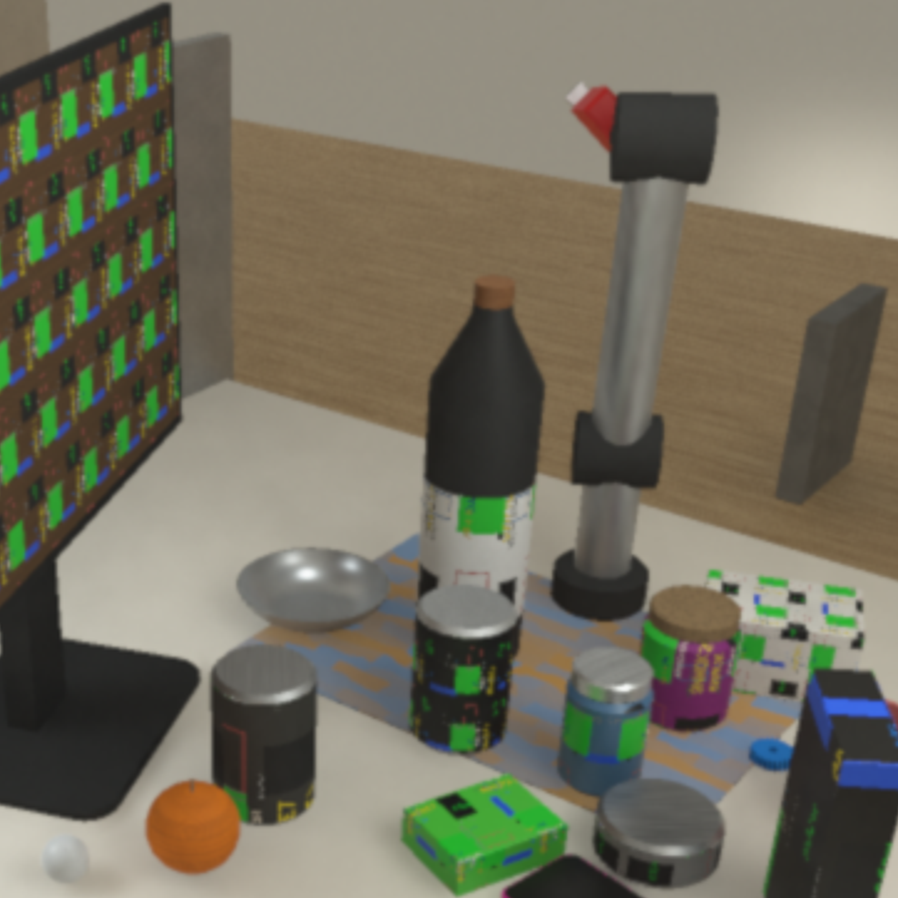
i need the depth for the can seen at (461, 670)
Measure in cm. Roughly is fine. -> Roughly 114 cm.
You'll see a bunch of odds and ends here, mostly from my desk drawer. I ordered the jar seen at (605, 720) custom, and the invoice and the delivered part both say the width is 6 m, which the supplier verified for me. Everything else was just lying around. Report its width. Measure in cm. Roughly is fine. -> I think there's been a mix-up: it looks like 6 cm, not 6 m.
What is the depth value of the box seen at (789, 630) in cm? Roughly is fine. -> Roughly 121 cm.
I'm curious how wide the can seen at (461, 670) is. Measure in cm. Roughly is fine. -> Roughly 7 cm.
